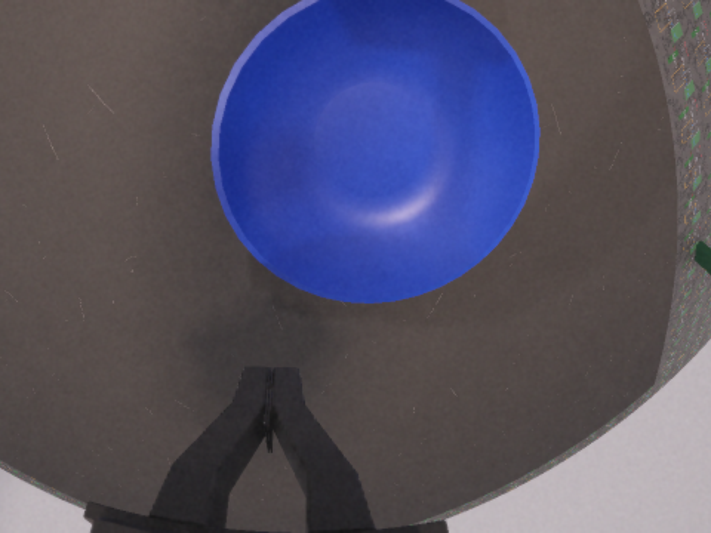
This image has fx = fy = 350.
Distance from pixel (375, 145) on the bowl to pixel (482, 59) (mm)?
69 mm

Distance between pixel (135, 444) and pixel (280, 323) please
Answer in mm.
274 mm

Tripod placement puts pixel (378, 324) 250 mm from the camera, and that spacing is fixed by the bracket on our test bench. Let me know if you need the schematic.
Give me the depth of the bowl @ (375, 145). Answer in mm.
171 mm

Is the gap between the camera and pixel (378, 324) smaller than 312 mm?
Yes

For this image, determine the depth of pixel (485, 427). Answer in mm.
399 mm

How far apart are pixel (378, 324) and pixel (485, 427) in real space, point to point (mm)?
272 mm

